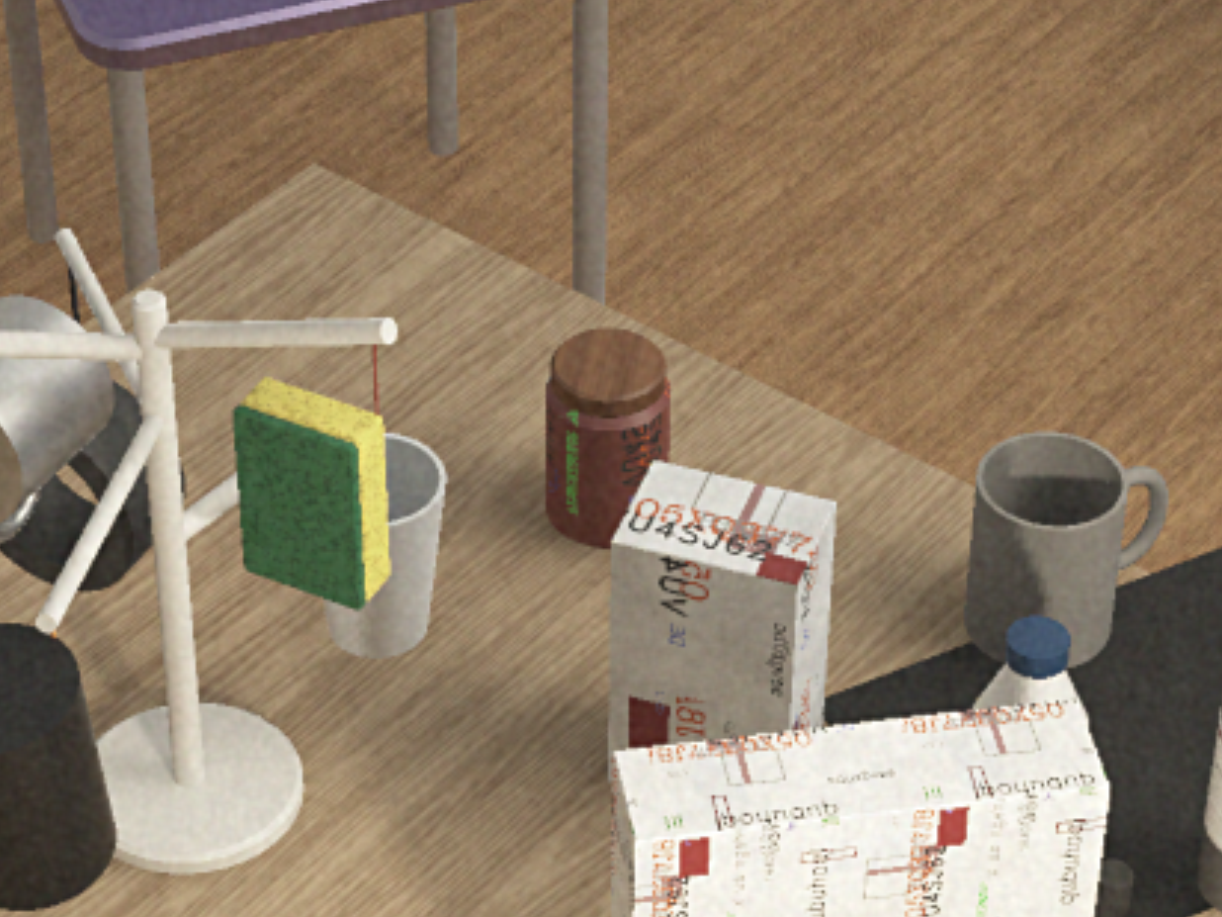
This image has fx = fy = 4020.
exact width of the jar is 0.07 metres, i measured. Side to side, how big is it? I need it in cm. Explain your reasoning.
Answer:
Physical size = 7.0 cm (from the question)
There's nothing to calculate: the width is 7.0 cm.
